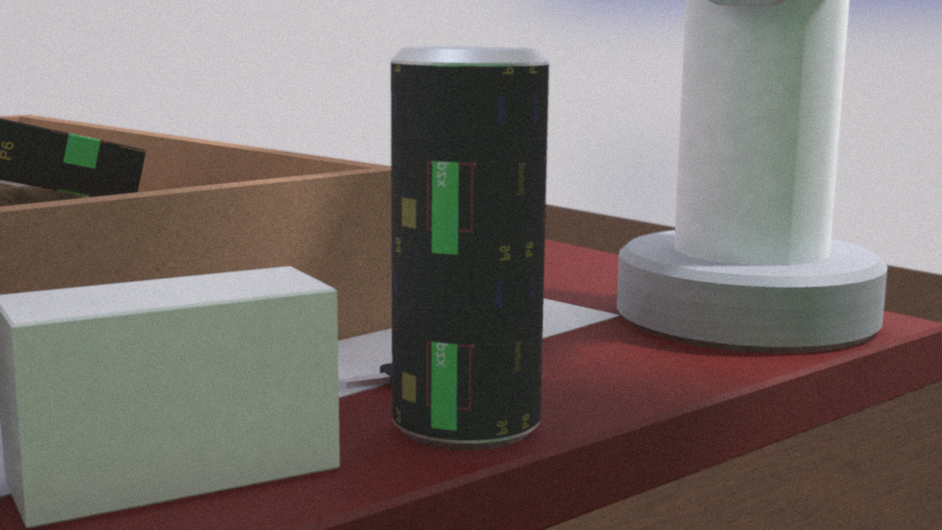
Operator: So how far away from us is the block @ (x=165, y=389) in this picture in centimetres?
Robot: about 33.8 centimetres
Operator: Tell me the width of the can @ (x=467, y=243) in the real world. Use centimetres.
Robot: about 5.1 centimetres
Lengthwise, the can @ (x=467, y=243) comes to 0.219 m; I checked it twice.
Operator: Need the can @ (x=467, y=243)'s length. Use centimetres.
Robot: 21.9 centimetres
